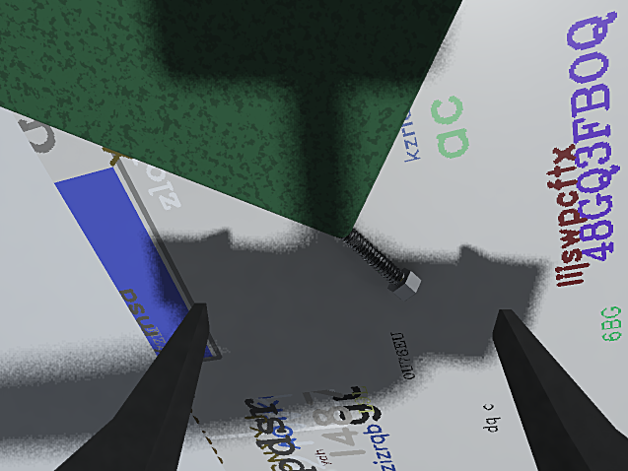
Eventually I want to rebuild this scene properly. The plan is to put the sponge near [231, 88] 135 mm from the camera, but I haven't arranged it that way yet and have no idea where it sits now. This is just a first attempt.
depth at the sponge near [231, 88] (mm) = 116
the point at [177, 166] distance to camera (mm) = 128
